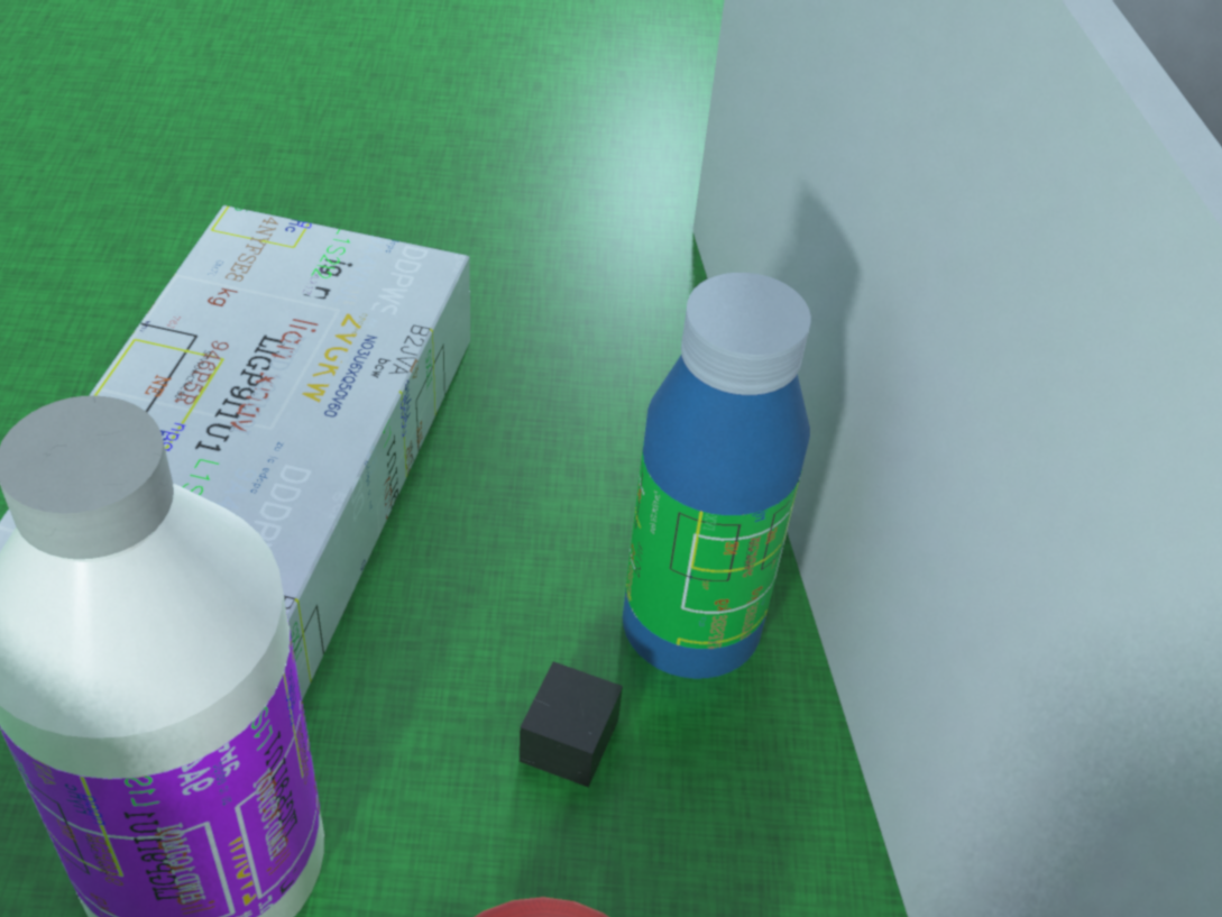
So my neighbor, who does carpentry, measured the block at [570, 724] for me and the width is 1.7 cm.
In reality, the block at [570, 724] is 1.7 cm wide.
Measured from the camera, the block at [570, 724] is 28.4 cm away.
